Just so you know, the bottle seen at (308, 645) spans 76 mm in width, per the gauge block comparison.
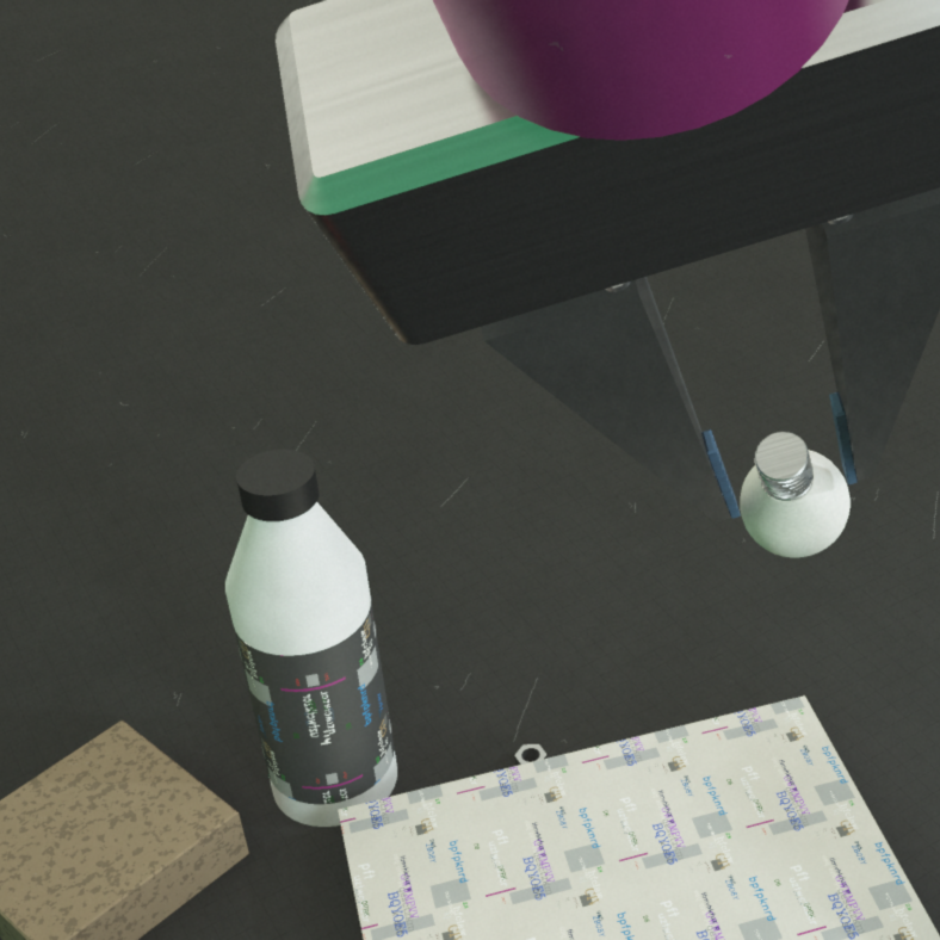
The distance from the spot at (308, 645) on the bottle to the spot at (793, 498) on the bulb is 456 mm.
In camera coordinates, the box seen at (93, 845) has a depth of 863 mm.
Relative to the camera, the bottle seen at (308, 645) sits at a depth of 833 mm.
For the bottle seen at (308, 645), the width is 76 mm.
